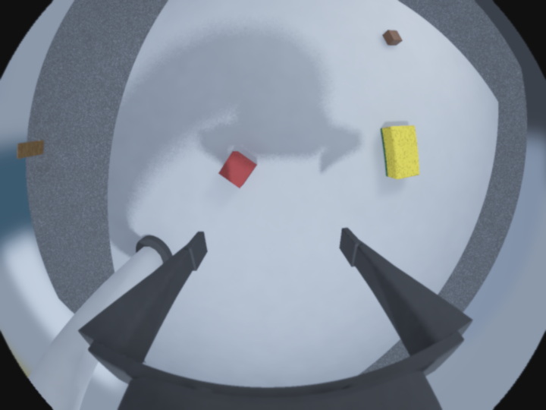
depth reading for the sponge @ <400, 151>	23.8 centimeters
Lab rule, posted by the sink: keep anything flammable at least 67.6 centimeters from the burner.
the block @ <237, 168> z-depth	24.8 centimeters
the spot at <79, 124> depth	104.8 centimeters
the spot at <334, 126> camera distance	26.5 centimeters
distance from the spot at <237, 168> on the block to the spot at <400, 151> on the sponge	25.3 centimeters
